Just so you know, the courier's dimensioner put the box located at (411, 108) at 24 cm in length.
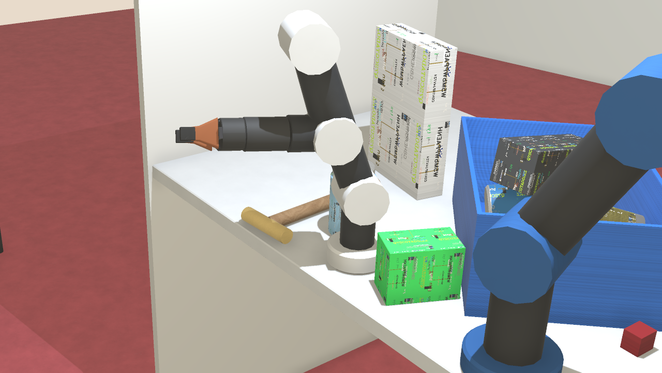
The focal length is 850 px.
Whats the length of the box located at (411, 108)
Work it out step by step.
Actual span = 24.0 cm (your figure)
No estimate is needed, so the answer is 24.0 cm.
